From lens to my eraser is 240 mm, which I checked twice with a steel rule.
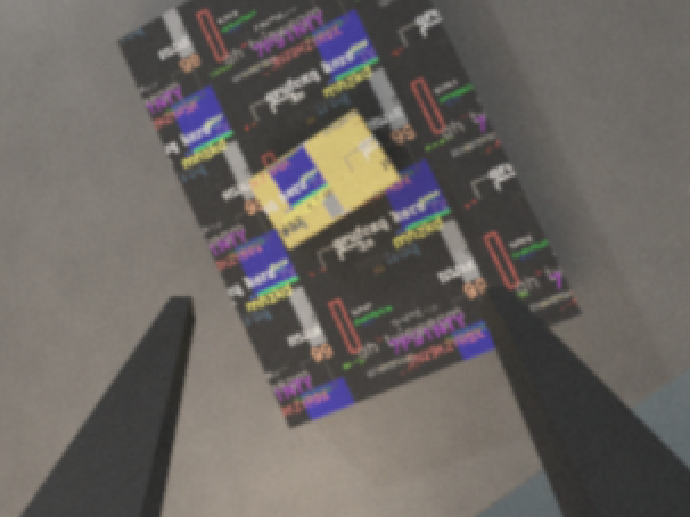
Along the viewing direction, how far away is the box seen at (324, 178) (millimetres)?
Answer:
307
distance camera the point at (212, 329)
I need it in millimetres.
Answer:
383
